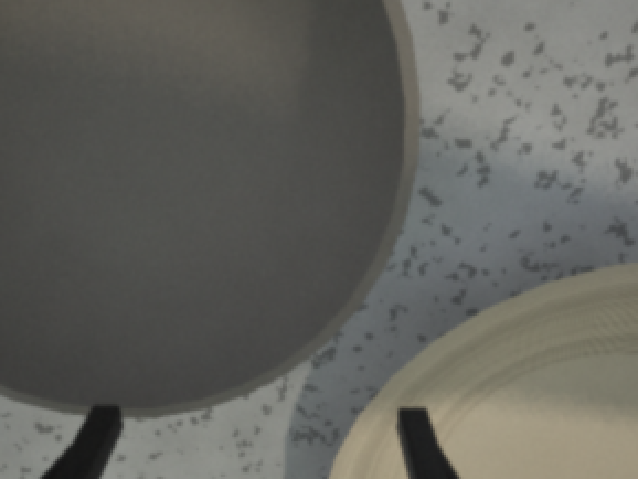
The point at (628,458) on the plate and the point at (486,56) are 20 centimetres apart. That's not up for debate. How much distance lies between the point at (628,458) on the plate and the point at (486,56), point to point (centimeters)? 20 cm
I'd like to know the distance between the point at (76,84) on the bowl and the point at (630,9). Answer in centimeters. approx. 19.8 cm
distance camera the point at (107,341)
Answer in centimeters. approx. 16.9 cm
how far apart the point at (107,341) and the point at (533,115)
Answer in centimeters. approx. 17.9 cm
